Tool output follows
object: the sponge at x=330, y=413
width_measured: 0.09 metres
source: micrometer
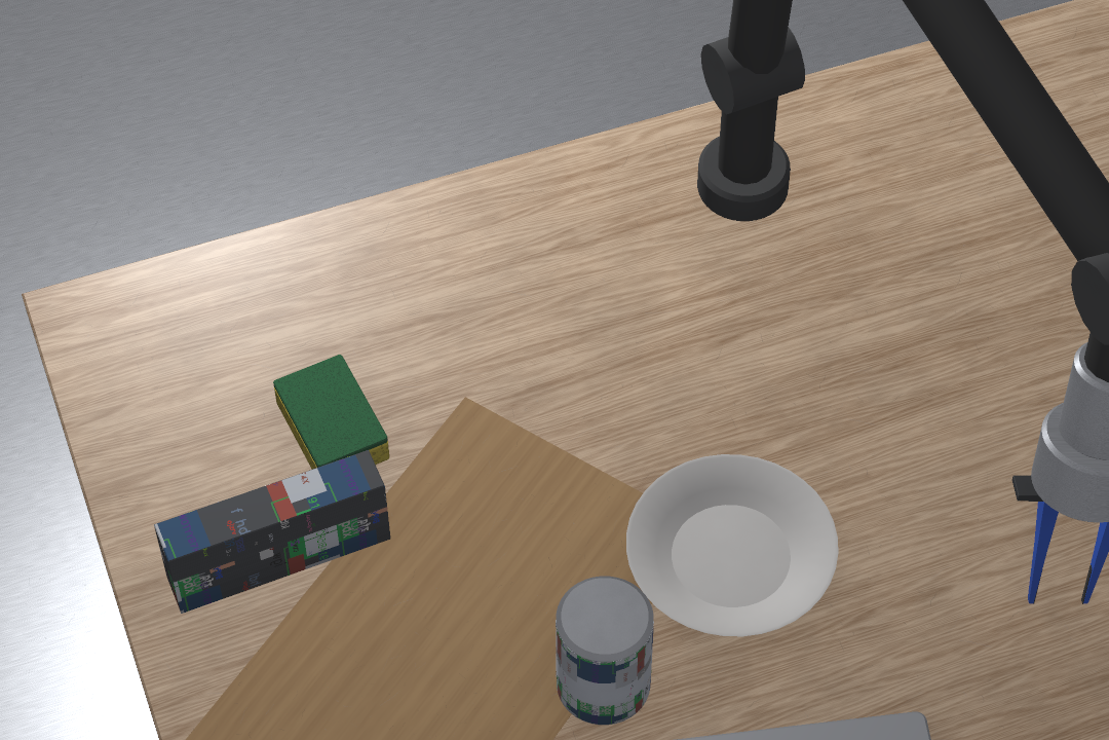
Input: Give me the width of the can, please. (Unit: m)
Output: 0.1
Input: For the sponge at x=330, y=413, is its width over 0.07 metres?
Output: Yes
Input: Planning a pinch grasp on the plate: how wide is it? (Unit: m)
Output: 0.23
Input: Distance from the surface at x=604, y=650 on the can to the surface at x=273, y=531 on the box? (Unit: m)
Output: 0.39
